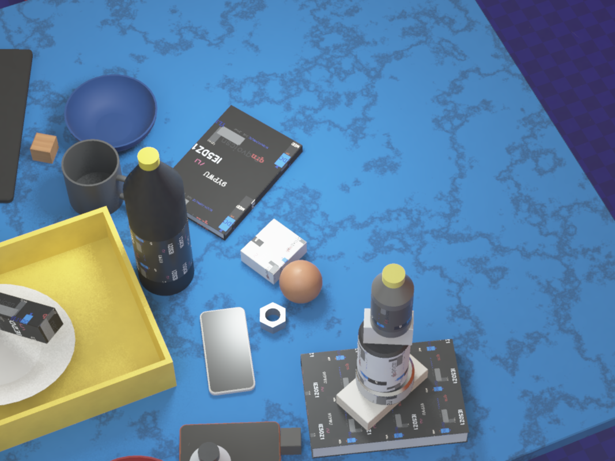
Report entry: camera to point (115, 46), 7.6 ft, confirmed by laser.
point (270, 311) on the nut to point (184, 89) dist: 1.3 ft.
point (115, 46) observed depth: 7.6 ft.
